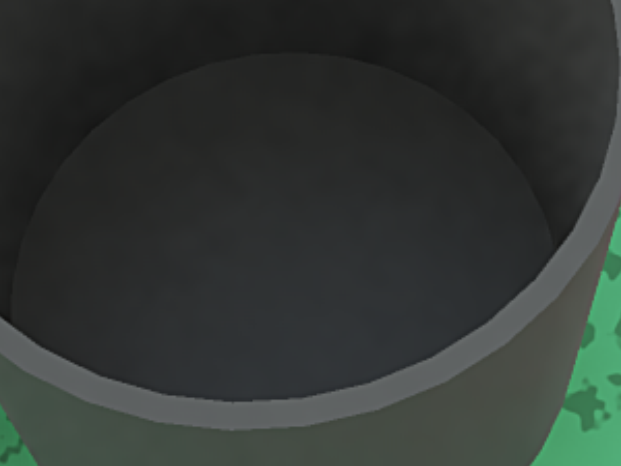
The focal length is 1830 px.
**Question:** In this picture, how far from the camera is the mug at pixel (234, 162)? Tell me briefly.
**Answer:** Estimated at 28 centimeters.

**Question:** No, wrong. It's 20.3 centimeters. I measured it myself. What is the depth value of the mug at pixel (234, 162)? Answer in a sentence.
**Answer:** The answer is 20.3 centimeters.

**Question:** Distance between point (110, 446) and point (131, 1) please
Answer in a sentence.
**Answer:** It comes to 5.9 centimeters.

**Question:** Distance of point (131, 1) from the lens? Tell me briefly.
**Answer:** 19 centimeters from the camera.

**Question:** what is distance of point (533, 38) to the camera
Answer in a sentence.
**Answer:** It's 17.7 centimeters away.

